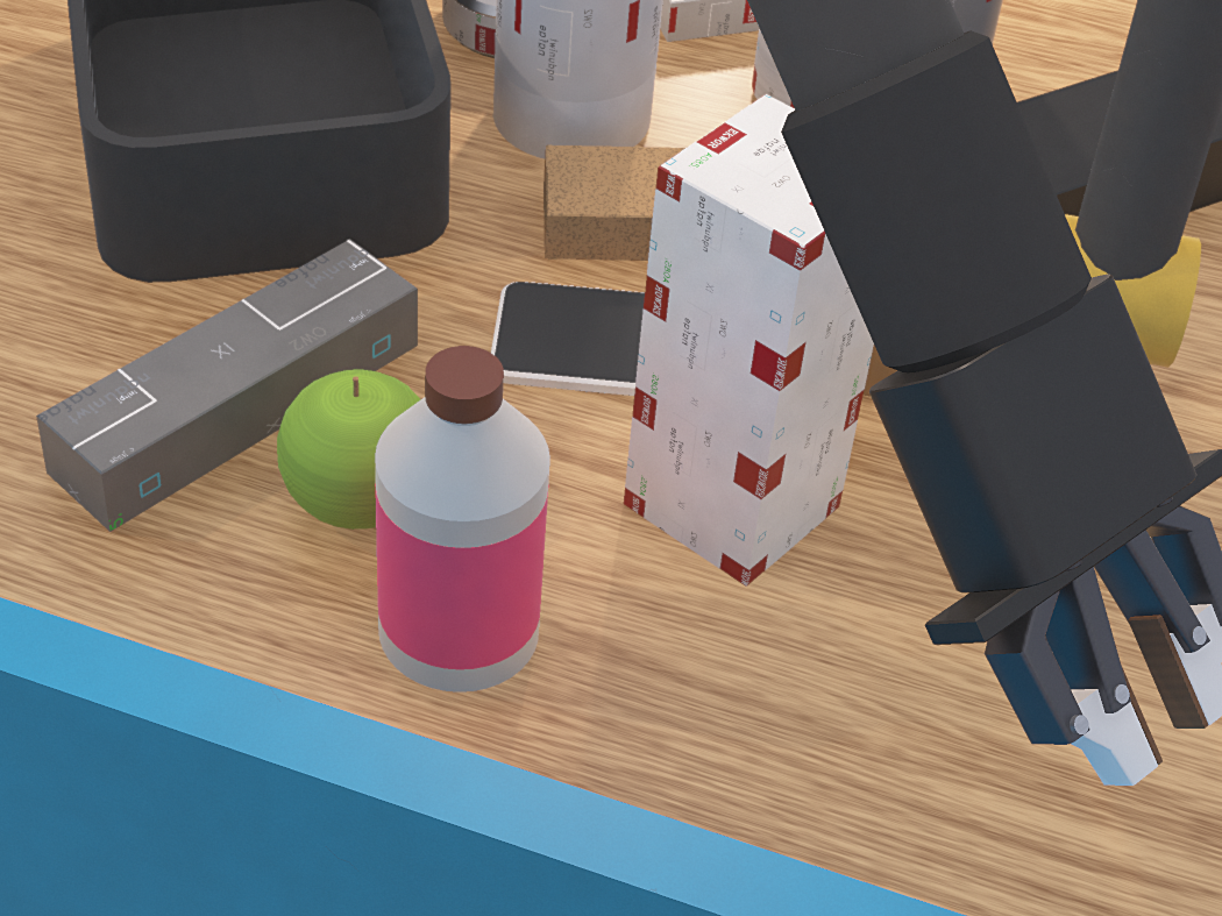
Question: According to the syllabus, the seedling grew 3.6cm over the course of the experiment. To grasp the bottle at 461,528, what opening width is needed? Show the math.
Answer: Depth ≈ 82.8 cm
Edge pixels: (376, 519), (545, 519)
Size in the image = 545 - 376 = 169 px
Focal length ≈ 2090 px
True size = depth * size in the image / focal length = 82.8 * 169 / 2090 = 6.7 cm
